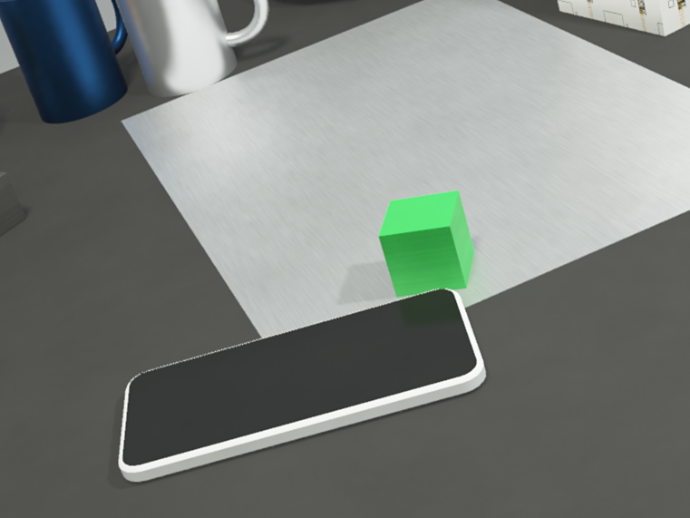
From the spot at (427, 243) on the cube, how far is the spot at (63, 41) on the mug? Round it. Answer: 44cm
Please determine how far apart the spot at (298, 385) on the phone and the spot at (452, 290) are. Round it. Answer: 9cm
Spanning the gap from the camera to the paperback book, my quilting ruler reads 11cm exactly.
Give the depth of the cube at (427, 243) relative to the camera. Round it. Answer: 60cm
